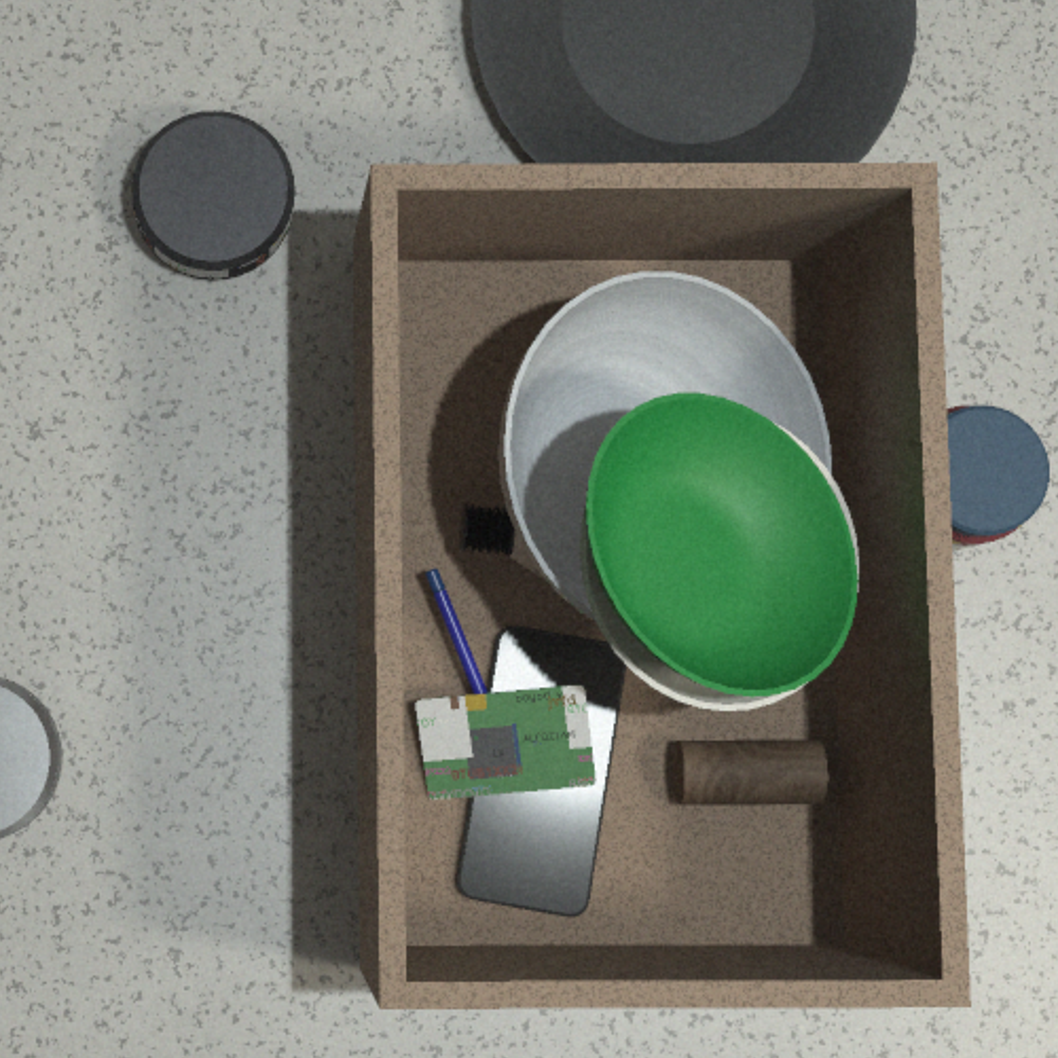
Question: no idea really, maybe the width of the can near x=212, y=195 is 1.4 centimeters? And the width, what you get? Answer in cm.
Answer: I'd estimate 8.3 centimeters.

